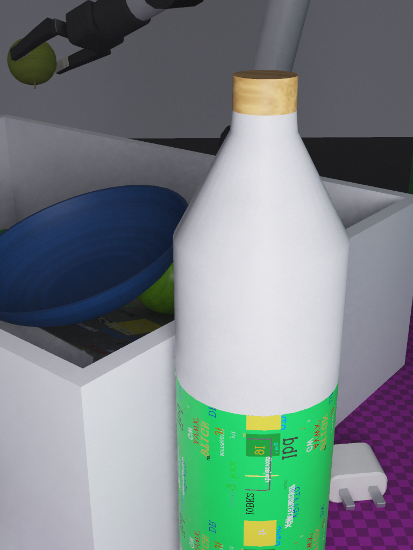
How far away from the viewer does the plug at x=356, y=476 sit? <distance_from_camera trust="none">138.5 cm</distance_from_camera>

about 51.6 cm

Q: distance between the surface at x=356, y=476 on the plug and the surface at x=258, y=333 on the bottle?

about 23 cm

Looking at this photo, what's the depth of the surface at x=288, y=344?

about 33.9 cm

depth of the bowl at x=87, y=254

about 62.9 cm

